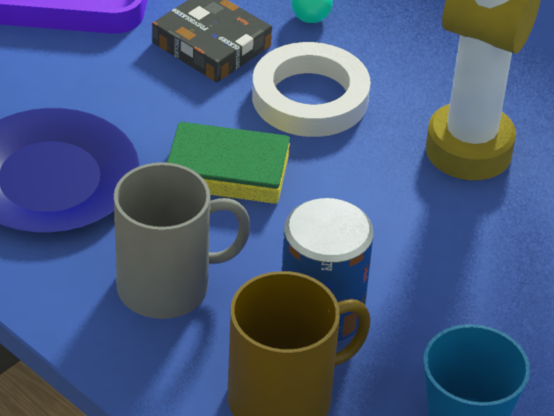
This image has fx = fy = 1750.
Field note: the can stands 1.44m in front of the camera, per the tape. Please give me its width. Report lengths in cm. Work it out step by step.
Depth = 144.0 cm, as given
Edge pixels: (283, 244), (370, 254)
Apparent size = √((370 - 283)² + (254 - 244)²) = 88 px
True size = depth × apparent size / focal length = 144.0 × 88 / 1750 = 7.2 cm
